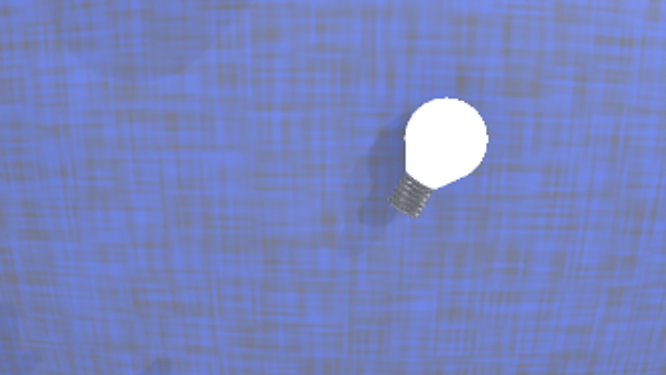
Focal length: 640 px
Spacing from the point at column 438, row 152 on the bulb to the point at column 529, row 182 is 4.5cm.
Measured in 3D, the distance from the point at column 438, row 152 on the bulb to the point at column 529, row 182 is 4.5cm.
